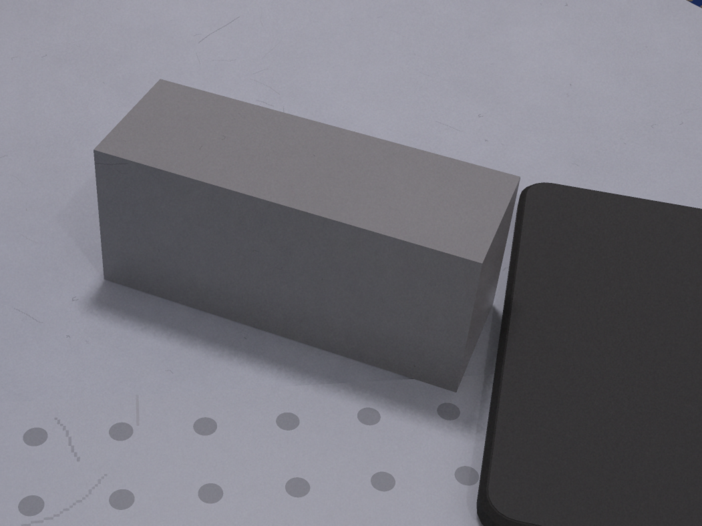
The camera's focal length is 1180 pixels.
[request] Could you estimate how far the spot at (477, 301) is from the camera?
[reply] ~31.8 centimetres
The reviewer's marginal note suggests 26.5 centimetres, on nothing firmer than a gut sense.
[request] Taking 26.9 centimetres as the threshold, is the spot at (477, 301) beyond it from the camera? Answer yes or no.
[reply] yes
